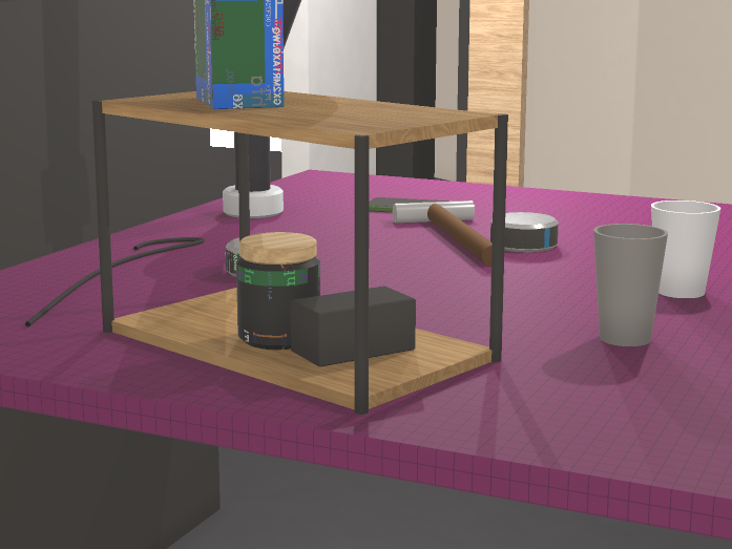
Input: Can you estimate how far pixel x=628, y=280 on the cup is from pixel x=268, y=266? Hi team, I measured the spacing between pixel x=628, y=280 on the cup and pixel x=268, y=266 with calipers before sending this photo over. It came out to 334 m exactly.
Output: 334 m can't be right. It looks like about 334 millimeters.
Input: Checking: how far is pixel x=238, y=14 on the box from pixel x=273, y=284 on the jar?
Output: 241 millimeters
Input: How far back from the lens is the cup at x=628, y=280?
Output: 1179 millimeters
